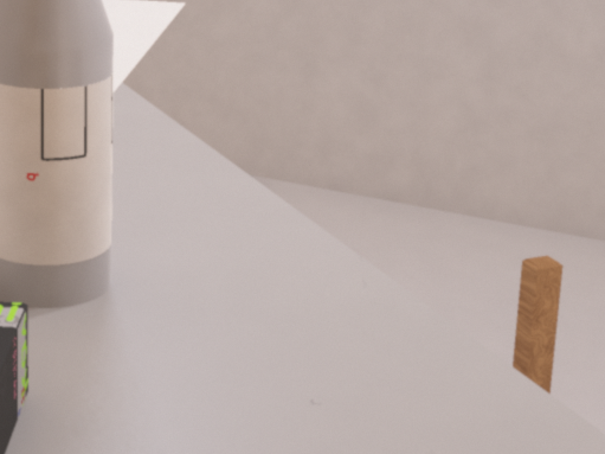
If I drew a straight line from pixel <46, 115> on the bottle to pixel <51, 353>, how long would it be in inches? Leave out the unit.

2.9

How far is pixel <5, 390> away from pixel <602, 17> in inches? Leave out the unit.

107

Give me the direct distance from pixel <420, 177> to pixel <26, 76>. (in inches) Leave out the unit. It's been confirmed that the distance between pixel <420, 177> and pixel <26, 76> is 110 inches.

110

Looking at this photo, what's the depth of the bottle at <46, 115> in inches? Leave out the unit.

20

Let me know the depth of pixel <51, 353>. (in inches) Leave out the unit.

19.6

